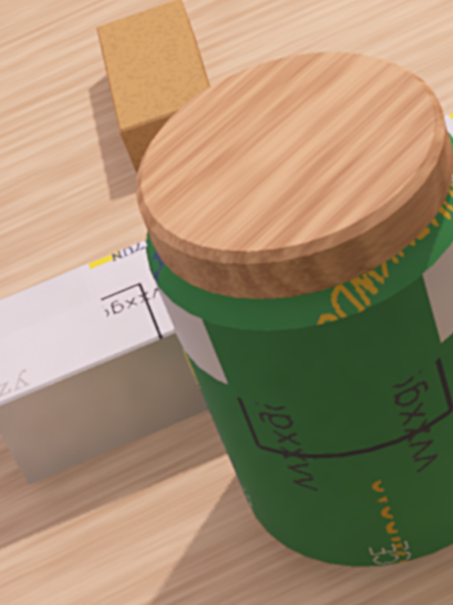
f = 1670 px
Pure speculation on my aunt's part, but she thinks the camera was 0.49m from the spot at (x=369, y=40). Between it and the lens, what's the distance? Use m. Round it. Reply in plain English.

The camera is separated from the spot at (x=369, y=40) by 0.61m.

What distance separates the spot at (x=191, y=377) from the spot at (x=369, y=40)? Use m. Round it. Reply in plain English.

Straight-line distance, the spot at (x=191, y=377) to the spot at (x=369, y=40): 0.18m.

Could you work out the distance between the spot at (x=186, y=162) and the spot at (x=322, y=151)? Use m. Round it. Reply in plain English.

Going straight from the spot at (x=186, y=162) to the spot at (x=322, y=151) covers 0.03m.

